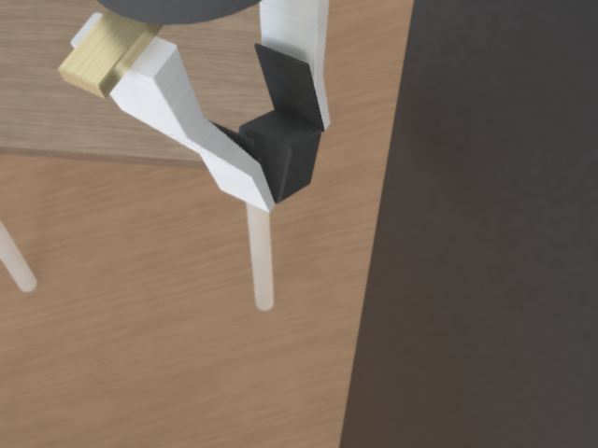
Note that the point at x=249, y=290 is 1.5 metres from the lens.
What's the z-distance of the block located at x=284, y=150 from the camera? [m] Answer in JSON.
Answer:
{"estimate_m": 0.347}
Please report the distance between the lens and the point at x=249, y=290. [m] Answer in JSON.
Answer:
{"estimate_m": 1.5}
